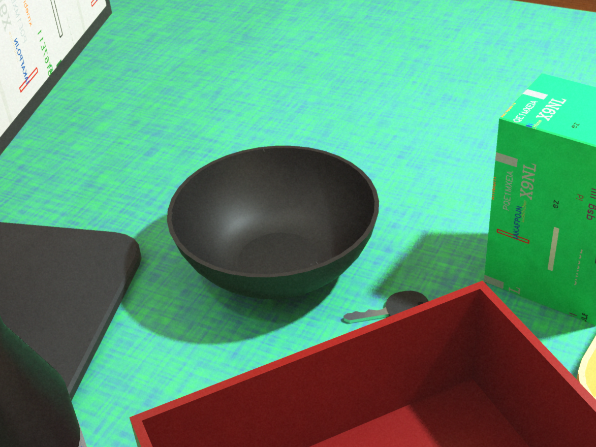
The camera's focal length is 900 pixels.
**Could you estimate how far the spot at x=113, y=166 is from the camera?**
72.8 cm

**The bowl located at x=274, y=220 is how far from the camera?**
65.1 cm

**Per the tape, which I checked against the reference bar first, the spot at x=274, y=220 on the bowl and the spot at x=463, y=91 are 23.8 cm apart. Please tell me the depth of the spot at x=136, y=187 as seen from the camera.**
70.3 cm

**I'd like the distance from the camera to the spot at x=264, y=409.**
46.5 cm

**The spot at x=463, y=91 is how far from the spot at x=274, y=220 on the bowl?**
23.8 cm

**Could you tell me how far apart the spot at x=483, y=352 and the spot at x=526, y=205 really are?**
9.5 cm

